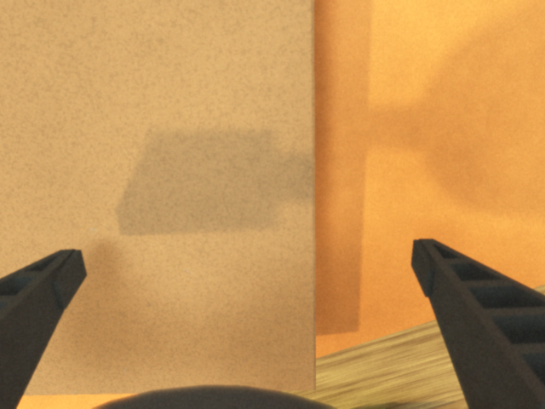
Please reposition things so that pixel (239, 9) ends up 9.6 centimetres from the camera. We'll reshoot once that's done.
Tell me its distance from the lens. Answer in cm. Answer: About 12.3 centimetres.
